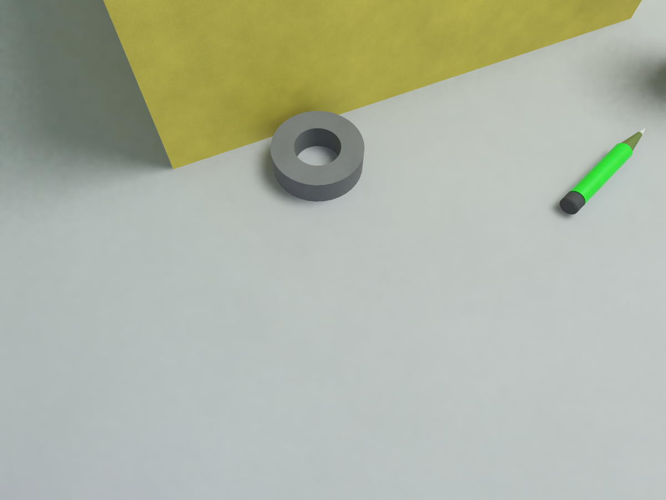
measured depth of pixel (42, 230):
34.1 cm.
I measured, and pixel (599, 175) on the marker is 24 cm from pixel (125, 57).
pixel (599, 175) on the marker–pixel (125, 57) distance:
24 cm.
